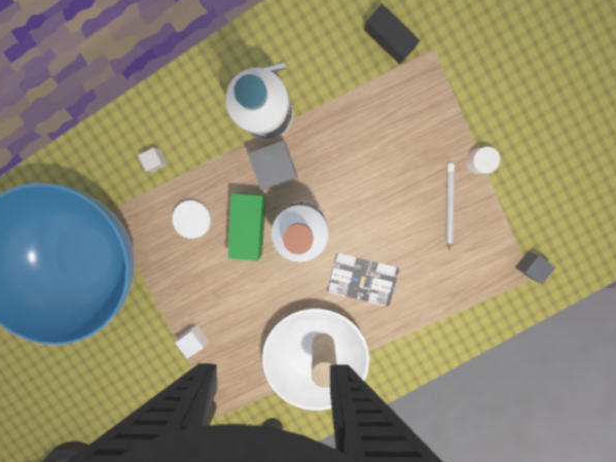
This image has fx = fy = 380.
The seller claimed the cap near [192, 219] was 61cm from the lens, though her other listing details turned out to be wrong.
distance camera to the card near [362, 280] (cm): 50
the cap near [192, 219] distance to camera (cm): 48
